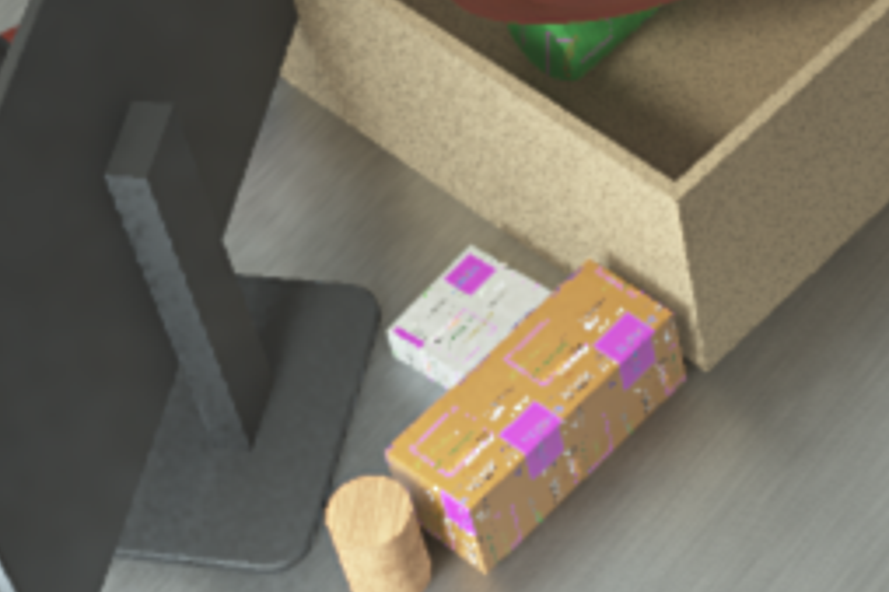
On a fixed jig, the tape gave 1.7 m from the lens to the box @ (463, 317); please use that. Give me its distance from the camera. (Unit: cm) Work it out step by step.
Distance ≈ 170.0 cm (your figure)
There's nothing to calculate: the depth is 170.0 cm.
